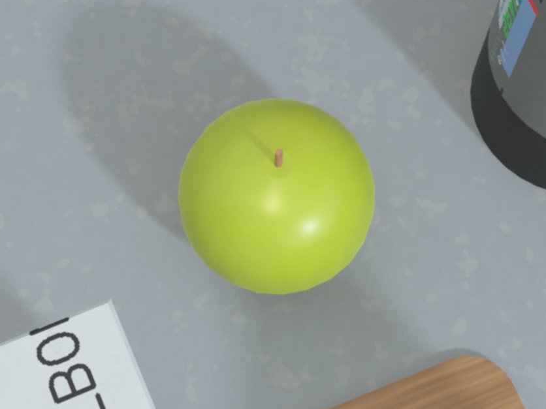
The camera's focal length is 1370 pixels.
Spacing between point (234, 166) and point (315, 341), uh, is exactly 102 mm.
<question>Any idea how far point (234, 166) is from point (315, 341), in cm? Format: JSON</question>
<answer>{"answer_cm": 10.2}</answer>
